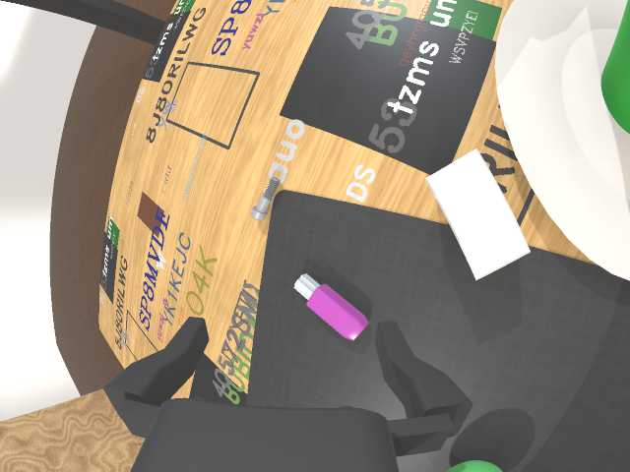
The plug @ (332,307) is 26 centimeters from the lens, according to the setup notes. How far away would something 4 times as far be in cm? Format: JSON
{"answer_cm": 104}
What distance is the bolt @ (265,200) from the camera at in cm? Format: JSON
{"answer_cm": 30}
